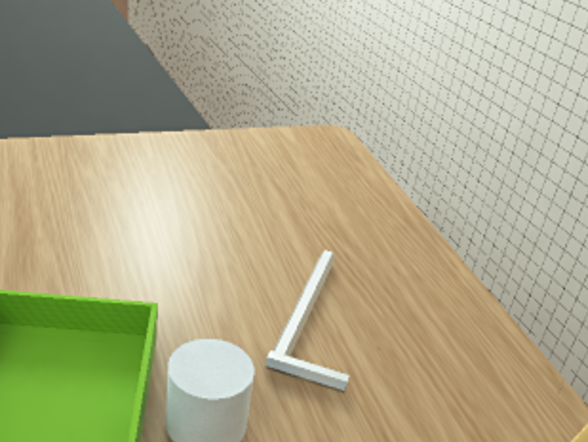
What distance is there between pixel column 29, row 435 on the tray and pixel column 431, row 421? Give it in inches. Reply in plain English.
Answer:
I get 5.7 inches.
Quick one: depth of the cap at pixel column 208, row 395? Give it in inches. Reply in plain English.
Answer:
Approximately 9.4 inches.
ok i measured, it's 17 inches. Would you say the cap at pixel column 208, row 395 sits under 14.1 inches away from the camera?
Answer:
nope
